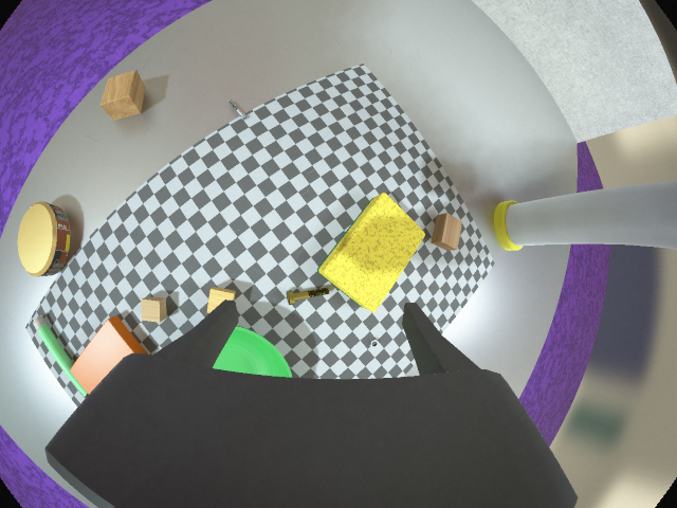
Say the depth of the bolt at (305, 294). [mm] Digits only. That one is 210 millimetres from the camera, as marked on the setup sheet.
210

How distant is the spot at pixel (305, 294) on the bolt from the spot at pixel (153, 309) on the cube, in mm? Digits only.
129

